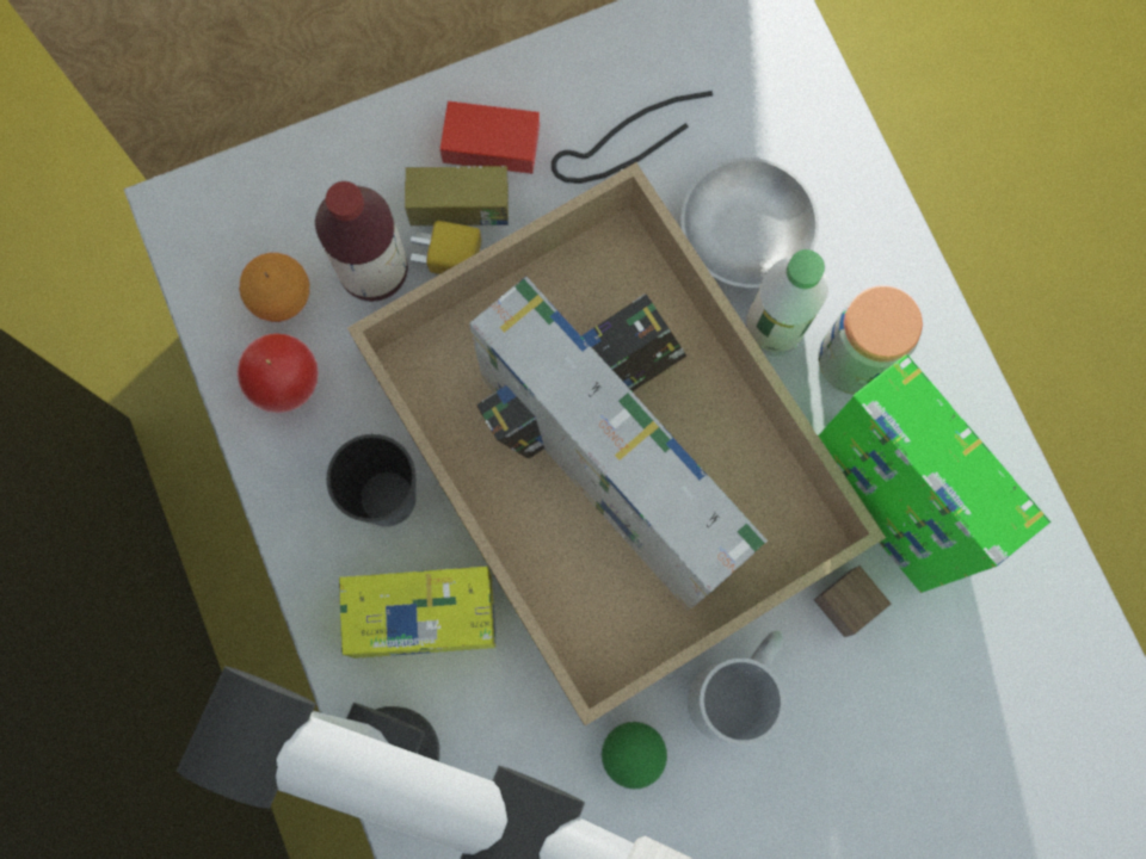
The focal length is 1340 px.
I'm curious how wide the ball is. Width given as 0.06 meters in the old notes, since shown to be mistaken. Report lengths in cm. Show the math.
Distance ≈ 112.5 cm
Opposite edges: (602, 755), (666, 755)
Size in the image = 666 - 602 = 64 px
Physical size = distance * size in the image / focal length = 112.5 * 64 / 1340 = 5.4 cm
